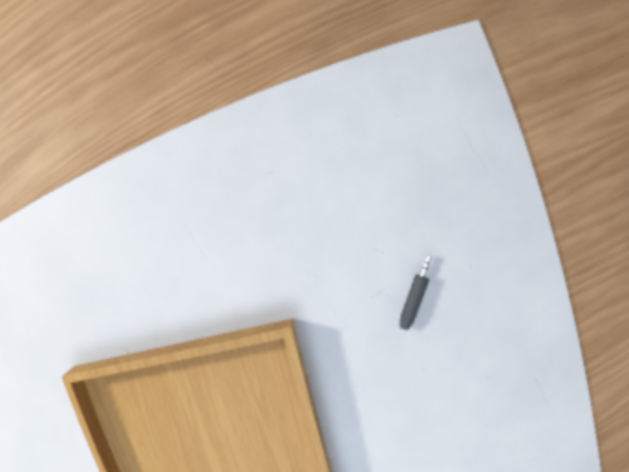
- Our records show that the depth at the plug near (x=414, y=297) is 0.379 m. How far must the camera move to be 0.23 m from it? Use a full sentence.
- Going by the figure you gave, it's 0.149 m.
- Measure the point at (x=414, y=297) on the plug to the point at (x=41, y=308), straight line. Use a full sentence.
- Going straight from the point at (x=414, y=297) on the plug to the point at (x=41, y=308) covers 0.316 m.
